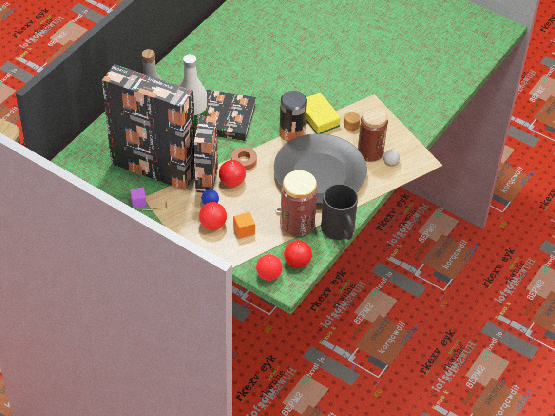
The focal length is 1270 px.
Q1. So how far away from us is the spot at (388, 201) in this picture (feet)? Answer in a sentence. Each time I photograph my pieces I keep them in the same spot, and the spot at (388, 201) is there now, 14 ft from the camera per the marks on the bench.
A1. It's 14 ft, as stated.

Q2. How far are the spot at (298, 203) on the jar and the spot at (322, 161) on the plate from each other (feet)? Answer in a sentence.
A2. It comes to 0.9 ft.

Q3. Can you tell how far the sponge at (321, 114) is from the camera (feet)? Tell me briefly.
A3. Depth: 10.6 ft.

